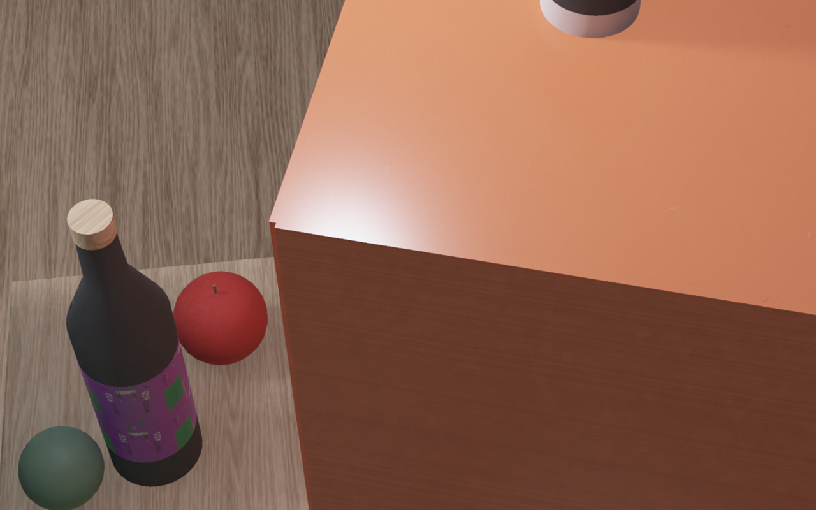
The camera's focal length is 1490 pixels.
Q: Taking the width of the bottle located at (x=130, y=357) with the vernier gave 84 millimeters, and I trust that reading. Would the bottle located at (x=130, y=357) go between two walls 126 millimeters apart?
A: yes
